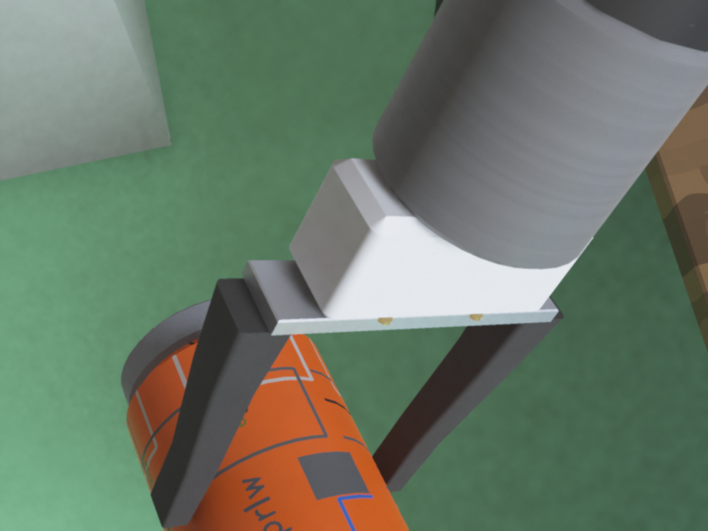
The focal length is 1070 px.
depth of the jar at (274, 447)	35 centimetres
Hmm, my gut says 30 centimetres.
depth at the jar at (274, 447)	35 centimetres
